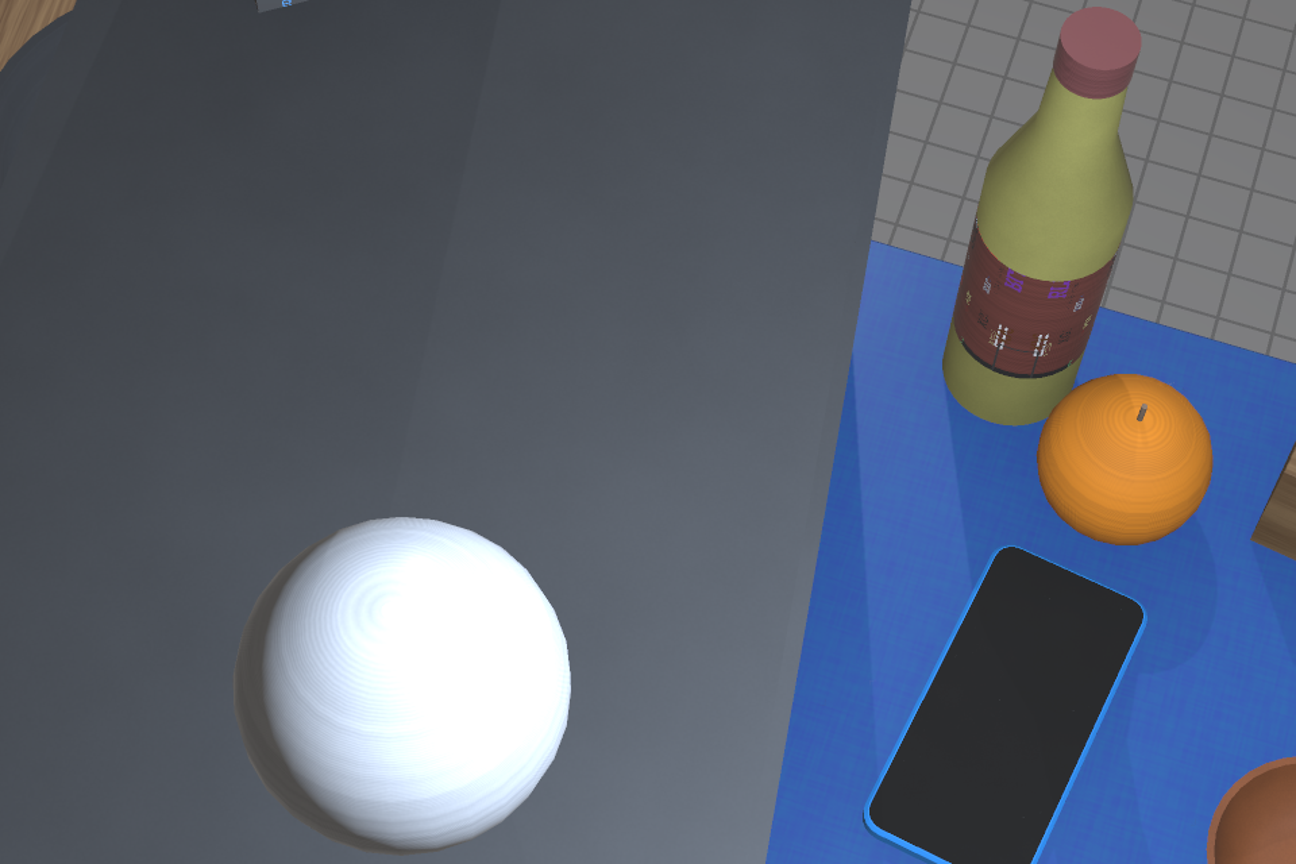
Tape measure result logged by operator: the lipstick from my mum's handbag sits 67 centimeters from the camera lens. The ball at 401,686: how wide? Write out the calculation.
Distance from the camera ≈ 49.2 cm
Edge pixels: (282, 804), (521, 566)
Size in the image = √((521 - 282)² + (804 - 566)²) = 337 px
Focal length ≈ 2380 px
Actual size = distance from the camera · size in the image / focal length = 49.2 · 337 / 2380 = 7.0 cm
